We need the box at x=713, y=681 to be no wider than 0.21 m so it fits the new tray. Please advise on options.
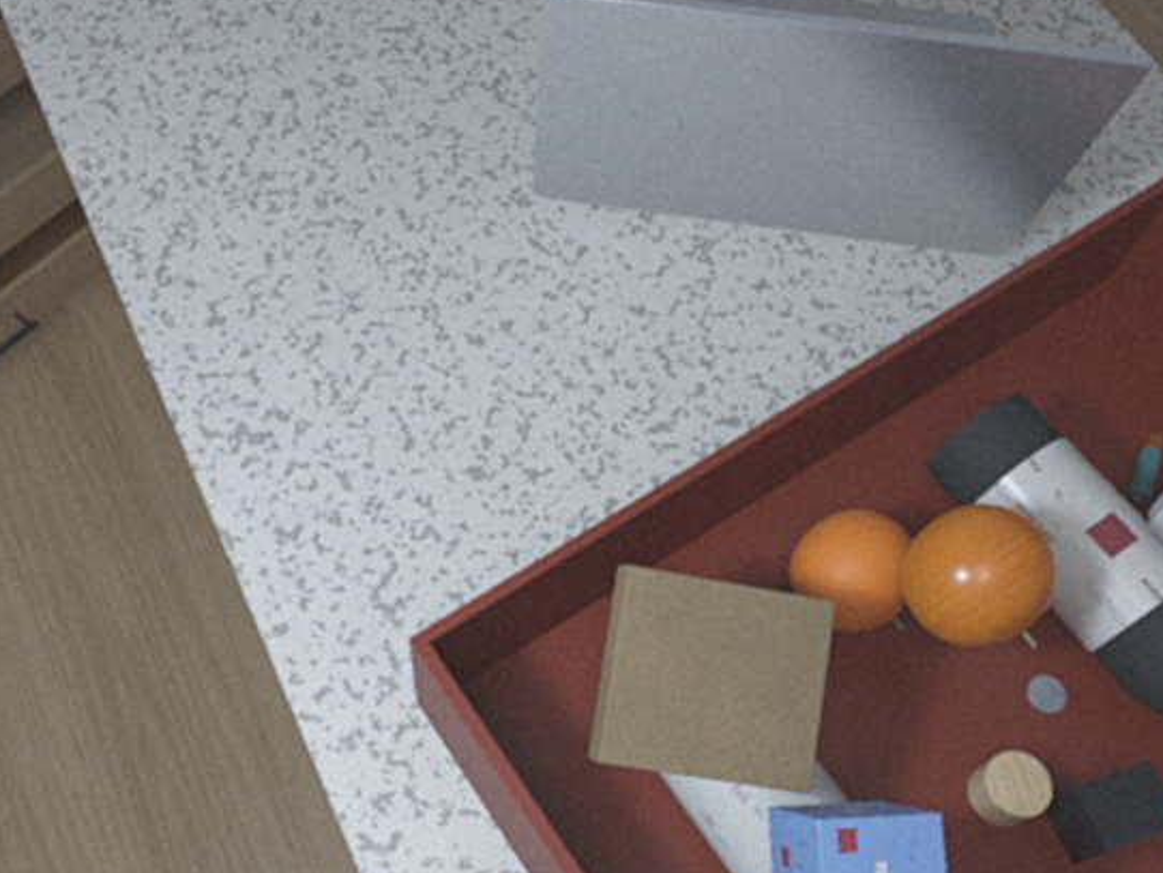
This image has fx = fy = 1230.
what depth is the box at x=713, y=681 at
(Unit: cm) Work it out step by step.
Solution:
Actual span ≈ 11.9 cm
Edge pixels: (603, 662), (823, 696)
Span in pixels = √((823 − 603)² + (696 − 662)²) = 223 px
Depth = focal length × actual span / span in pixels = 1230 × 11.9 / 223 = 65.6 cm
